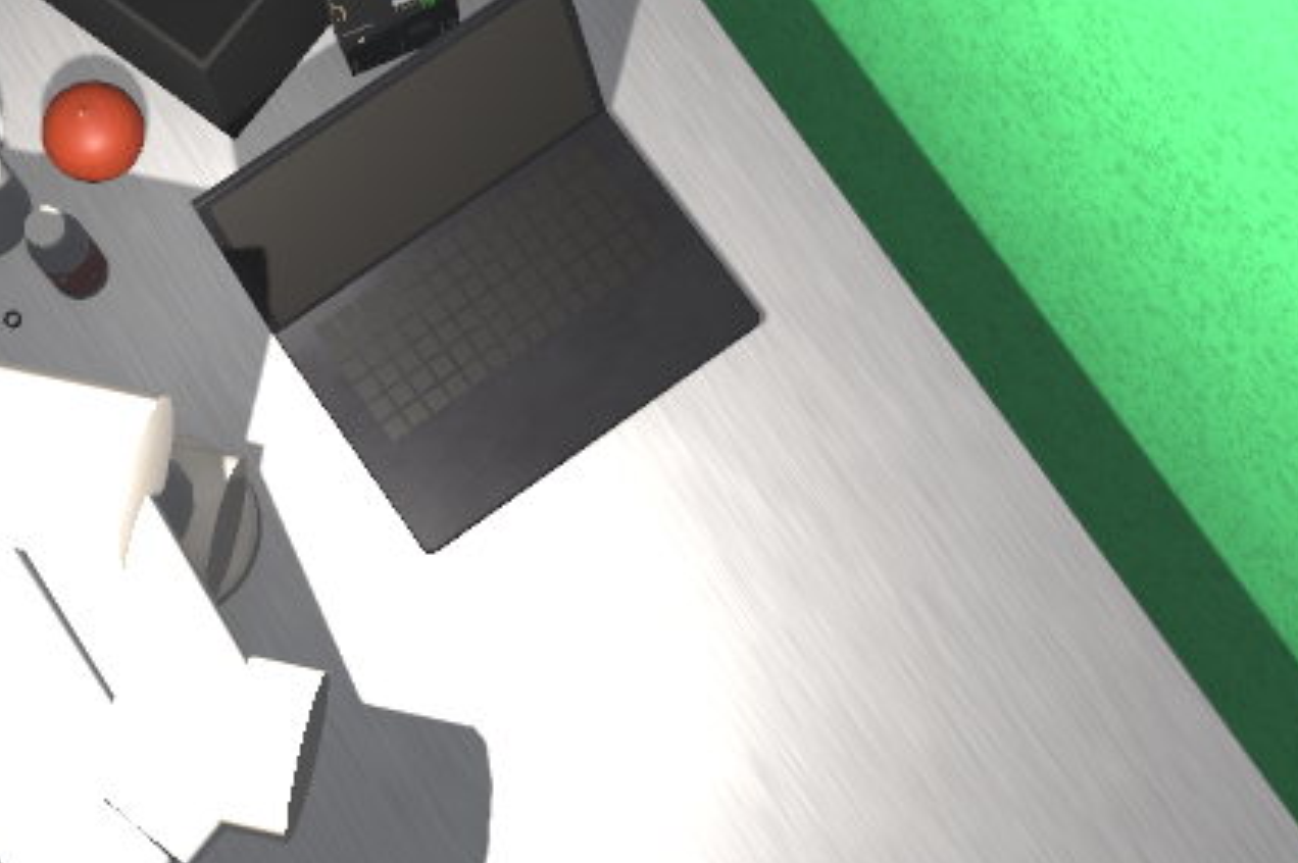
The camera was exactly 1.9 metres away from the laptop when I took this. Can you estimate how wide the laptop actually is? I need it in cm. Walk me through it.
Depth ≈ 190.0 cm (your figure)
Endpoints: (307, 381), (641, 158)
Apparent span = sqrt((641 - 307)^2 + (381 - 158)^2) = 402 px
Focal length ≈ 2330 px
True span = depth * apparent span / focal length = 190.0 * 402 / 2330 = 32.8 cm
